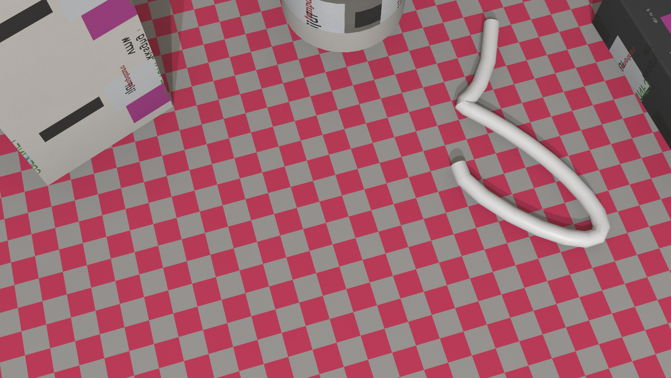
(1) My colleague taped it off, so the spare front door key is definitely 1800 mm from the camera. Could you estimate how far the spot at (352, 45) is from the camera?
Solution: 358 mm
